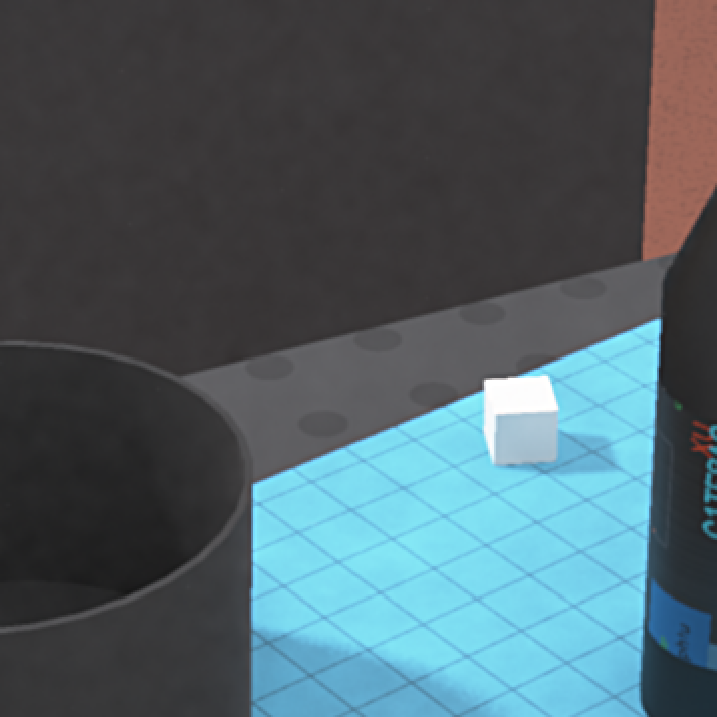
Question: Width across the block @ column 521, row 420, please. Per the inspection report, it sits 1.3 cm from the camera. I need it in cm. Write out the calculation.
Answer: 1.3 cm can't be right, so I'll go by the picture.
Distance ≈ 132.4 cm
Edges: (485, 421), (557, 421)
Size in pixels = 557 - 485 = 72 px
Focal length ≈ 2980 px
True size = distance · size in pixels / focal length = 132.4 · 72 / 2980 = 3.2 cm
